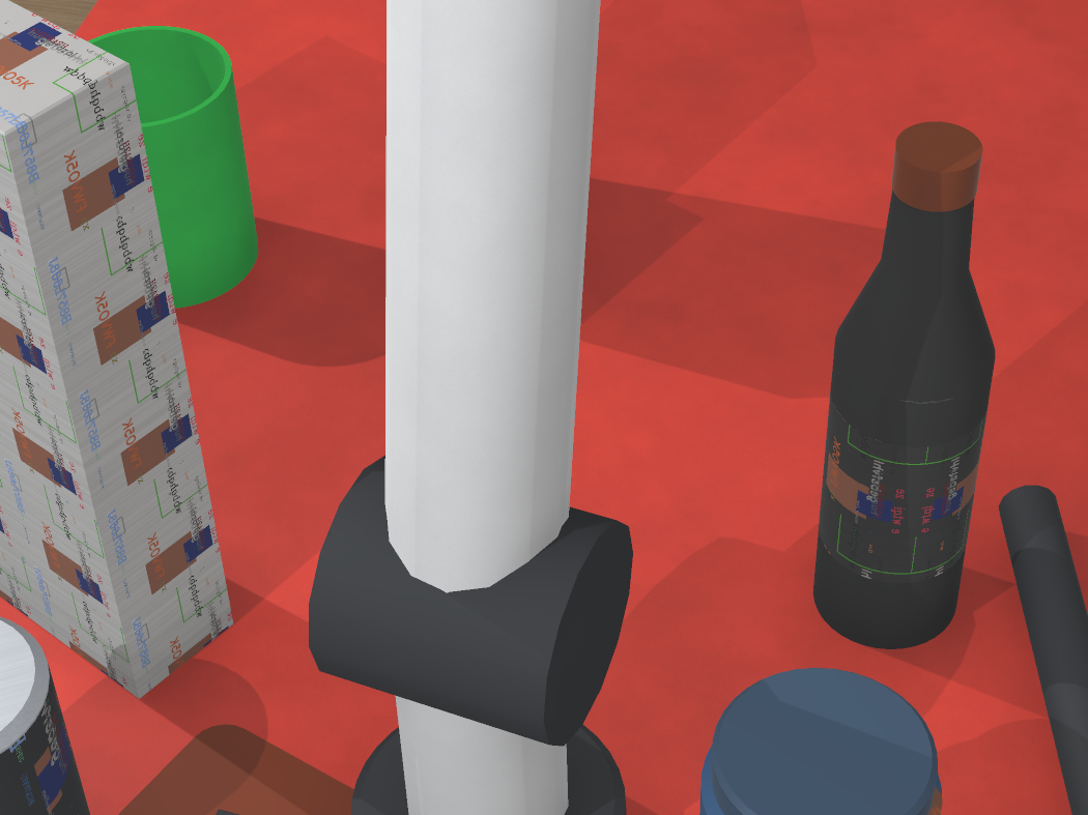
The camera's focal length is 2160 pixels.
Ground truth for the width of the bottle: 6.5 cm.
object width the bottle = 6.5 cm
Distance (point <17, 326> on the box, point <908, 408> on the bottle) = 36 cm
